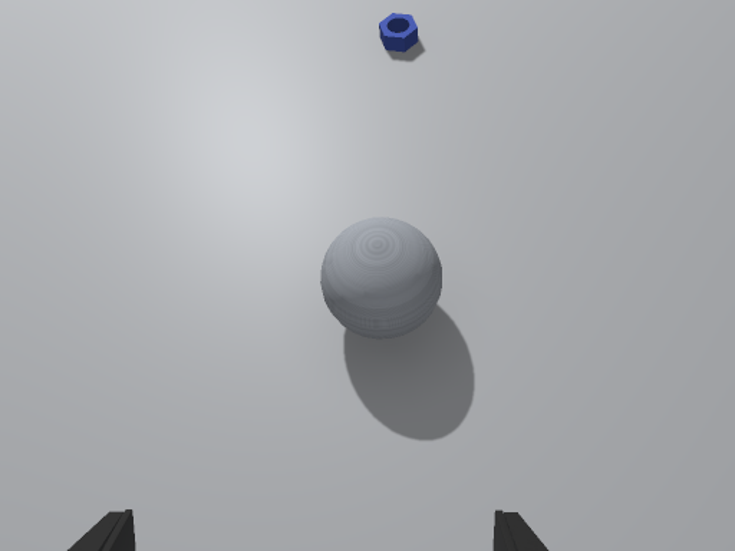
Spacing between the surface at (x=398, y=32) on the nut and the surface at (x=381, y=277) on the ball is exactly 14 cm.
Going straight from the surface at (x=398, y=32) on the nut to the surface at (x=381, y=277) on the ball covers 14 cm.
